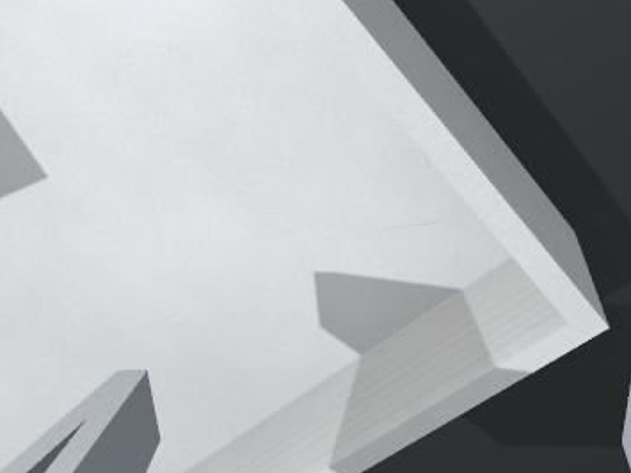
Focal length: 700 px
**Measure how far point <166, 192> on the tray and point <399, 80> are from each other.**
roughly 6.8 centimetres

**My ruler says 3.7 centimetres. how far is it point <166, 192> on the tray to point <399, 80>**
3.7 centimetres

